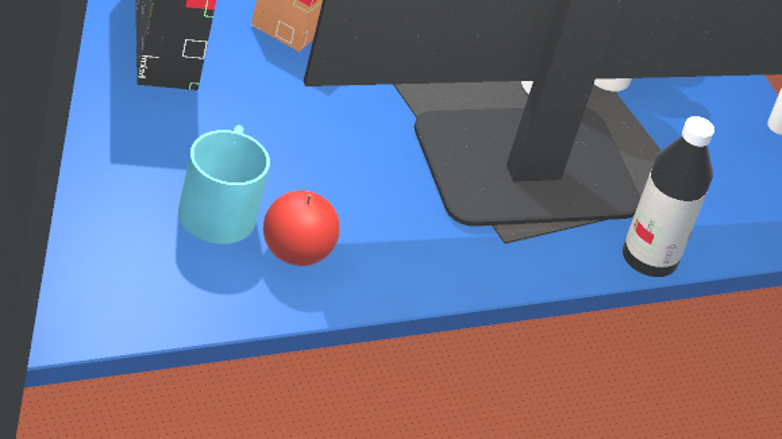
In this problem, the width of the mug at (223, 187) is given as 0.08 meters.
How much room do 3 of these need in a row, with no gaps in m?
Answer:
That would be 0.24 meters.
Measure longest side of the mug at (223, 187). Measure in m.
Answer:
0.12 meters end to end.
